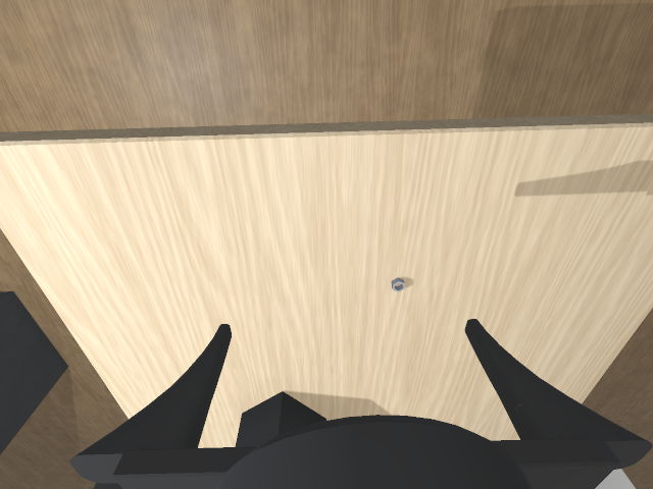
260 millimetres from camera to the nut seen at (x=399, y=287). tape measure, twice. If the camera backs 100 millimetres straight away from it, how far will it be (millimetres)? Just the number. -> 360
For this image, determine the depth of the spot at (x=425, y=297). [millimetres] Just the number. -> 270
